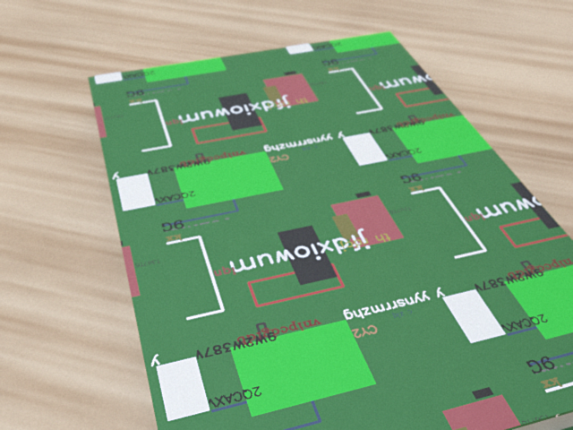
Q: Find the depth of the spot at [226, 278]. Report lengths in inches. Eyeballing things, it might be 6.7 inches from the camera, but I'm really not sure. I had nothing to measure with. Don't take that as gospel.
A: Roughly 7.8 inches
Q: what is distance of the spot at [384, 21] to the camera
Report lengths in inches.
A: Roughly 13.3 inches
